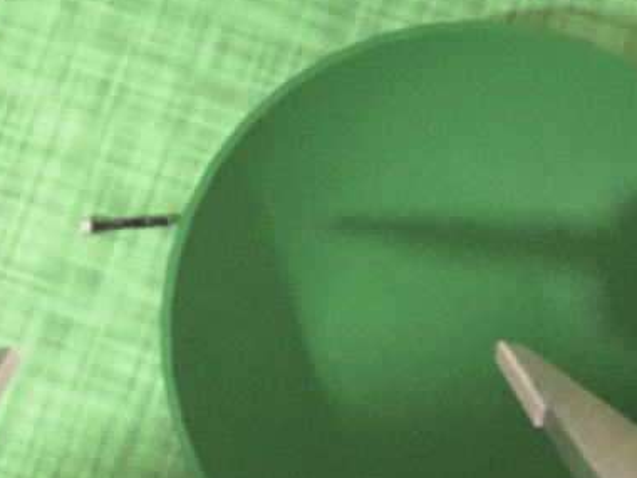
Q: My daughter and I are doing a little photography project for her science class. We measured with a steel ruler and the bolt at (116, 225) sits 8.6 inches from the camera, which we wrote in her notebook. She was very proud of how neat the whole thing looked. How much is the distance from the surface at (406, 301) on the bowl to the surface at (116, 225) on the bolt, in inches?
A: The segment joining the surface at (406, 301) on the bowl and the surface at (116, 225) on the bolt has a length of 3.9 inches.
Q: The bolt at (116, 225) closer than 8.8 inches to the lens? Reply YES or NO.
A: YES.
